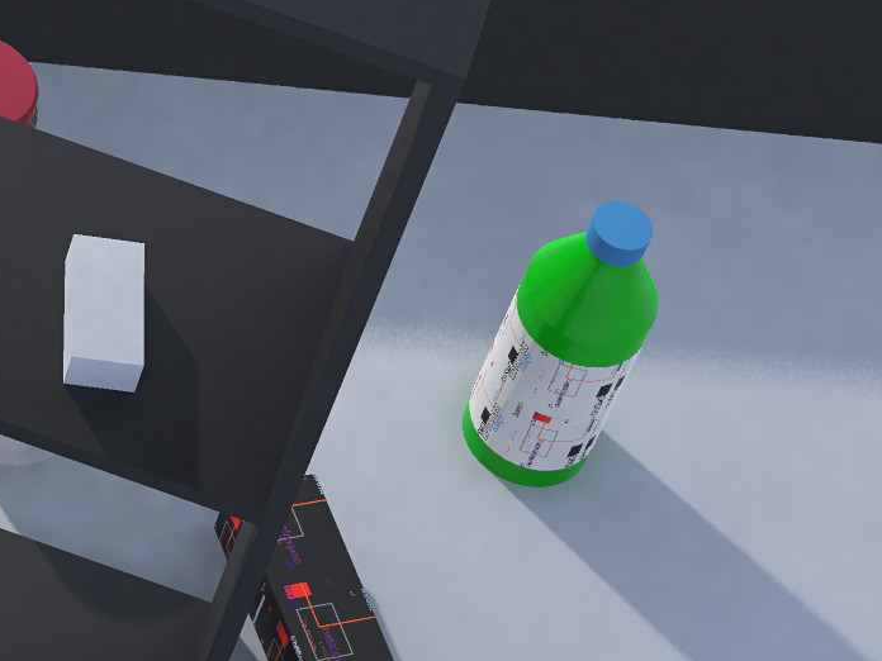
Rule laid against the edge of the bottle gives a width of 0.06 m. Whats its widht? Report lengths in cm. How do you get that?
Real size ≈ 6.0 cm (your figure)
So the width is 6.0 cm.
